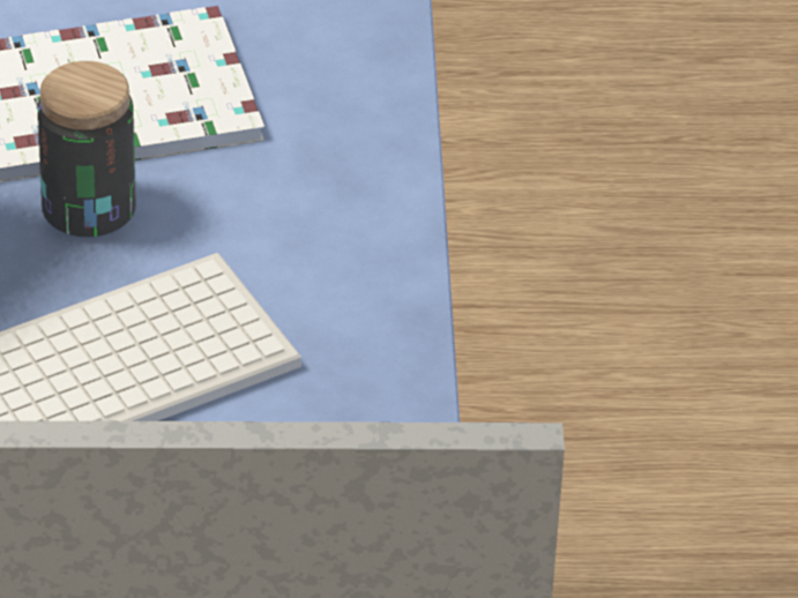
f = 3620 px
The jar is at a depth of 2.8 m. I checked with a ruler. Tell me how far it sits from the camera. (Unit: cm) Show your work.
Distance ~ 280.0 cm (given)
Answer: 280.0 cm
